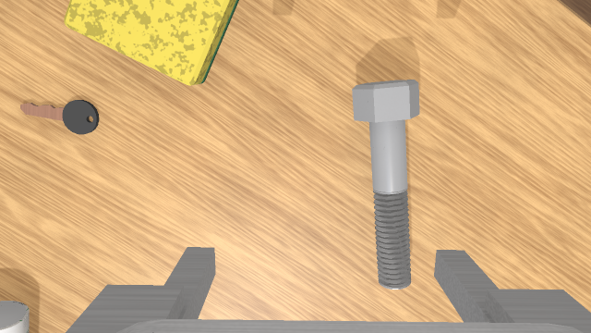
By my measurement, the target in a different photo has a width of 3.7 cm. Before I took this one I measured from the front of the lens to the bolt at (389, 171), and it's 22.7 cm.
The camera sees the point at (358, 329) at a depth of 6.7 cm.
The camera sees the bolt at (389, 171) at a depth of 22.7 cm.
